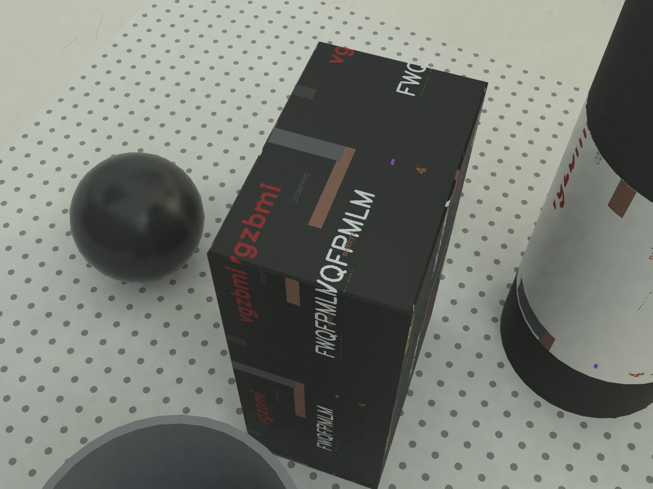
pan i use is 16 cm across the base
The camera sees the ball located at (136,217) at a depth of 36 cm.
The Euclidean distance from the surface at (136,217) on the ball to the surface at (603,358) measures 22 cm.
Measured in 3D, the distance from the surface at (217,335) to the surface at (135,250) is 6 cm.
